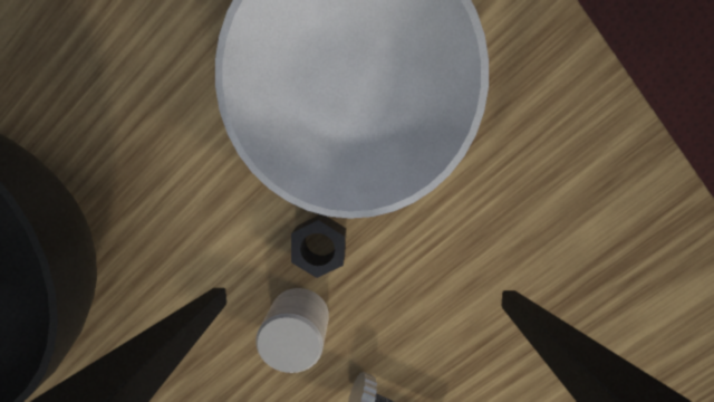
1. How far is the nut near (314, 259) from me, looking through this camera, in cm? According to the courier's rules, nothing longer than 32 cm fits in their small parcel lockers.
15.5 cm.
